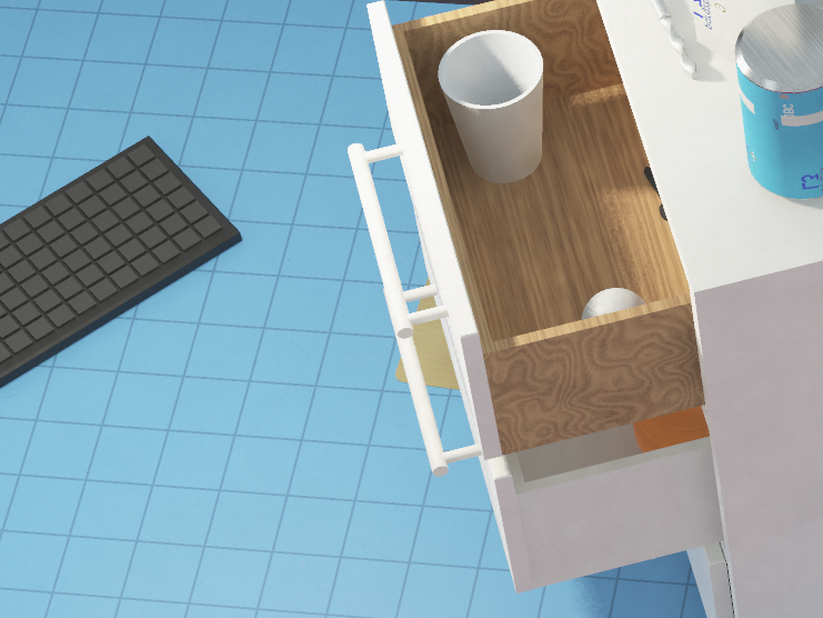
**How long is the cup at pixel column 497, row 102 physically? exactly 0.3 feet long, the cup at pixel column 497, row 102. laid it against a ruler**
0.3 feet

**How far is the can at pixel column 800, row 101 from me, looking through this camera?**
8.6 feet

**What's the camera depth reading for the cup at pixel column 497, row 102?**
9.5 feet

